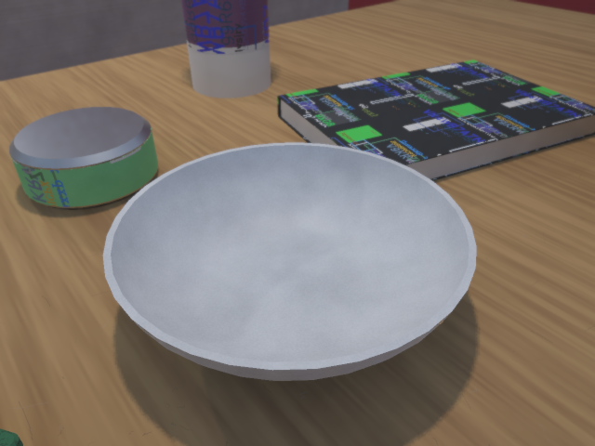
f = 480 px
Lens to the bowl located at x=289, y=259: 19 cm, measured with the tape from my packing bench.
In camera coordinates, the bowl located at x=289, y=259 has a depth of 19 cm.
